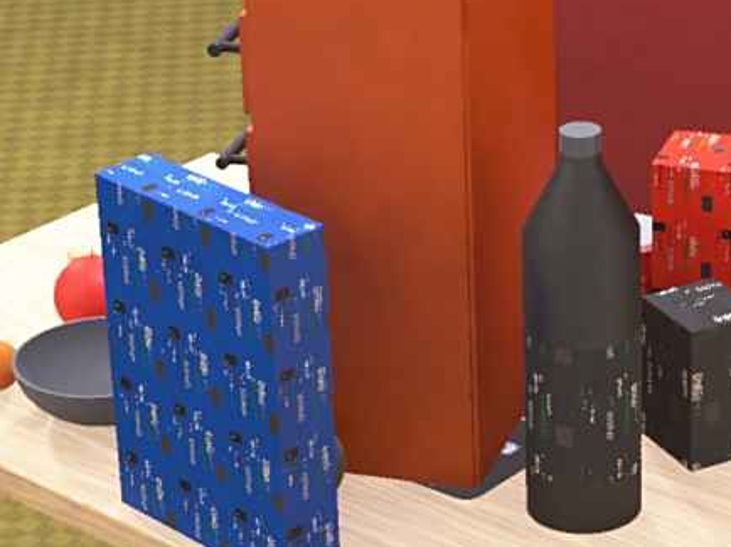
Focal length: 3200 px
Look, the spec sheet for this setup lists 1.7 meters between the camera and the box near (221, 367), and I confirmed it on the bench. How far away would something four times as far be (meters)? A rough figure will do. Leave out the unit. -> 6.8
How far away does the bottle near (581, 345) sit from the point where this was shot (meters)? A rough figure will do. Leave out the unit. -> 1.7
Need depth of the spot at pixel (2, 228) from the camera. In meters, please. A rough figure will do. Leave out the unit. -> 3.4
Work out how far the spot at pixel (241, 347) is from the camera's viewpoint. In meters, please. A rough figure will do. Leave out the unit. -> 1.7
